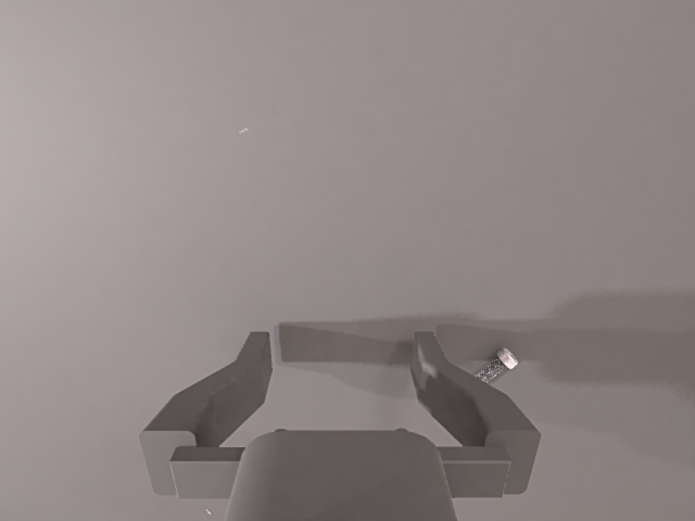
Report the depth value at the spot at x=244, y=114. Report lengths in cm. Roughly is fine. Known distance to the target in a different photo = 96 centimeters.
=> 14
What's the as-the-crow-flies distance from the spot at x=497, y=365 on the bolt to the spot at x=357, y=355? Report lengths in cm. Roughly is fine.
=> 7
